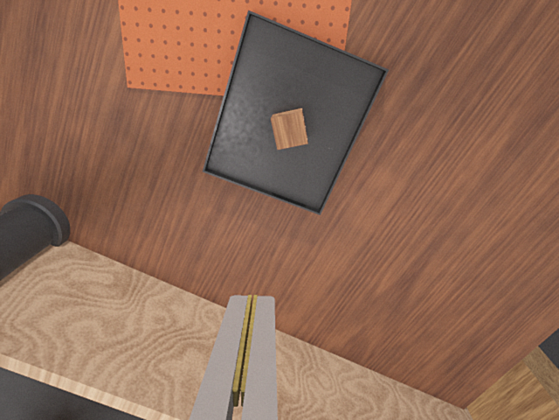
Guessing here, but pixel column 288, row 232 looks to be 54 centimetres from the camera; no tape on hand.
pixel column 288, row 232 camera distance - 46 centimetres
